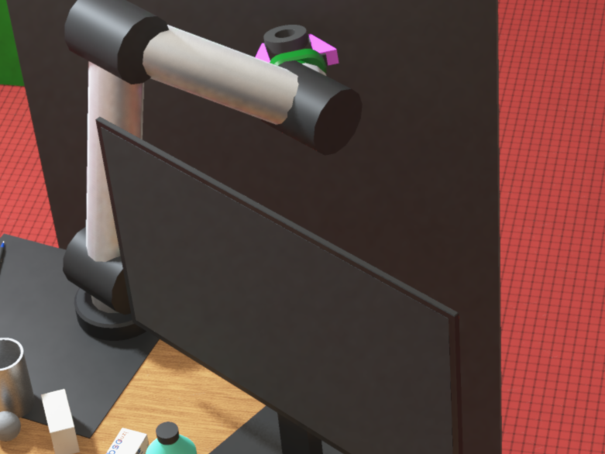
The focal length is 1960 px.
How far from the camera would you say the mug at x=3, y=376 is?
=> 2.75 m.
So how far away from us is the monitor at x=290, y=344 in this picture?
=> 2.51 m.
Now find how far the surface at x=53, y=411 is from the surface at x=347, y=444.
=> 0.45 m.
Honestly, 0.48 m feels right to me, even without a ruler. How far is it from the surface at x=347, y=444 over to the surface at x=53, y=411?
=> 0.45 m.
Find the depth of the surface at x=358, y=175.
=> 3.21 m.
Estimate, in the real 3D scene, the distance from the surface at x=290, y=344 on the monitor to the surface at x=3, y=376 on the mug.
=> 0.48 m.
